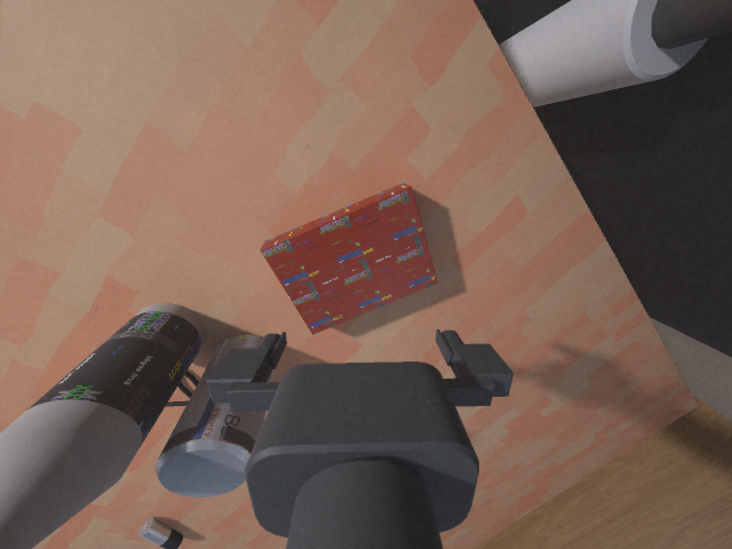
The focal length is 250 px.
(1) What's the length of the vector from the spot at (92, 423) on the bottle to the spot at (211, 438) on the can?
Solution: 2.6 inches
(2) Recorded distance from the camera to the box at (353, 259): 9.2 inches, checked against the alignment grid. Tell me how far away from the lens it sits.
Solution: 9.2 inches
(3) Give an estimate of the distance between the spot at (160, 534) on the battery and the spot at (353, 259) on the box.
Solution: 21 inches
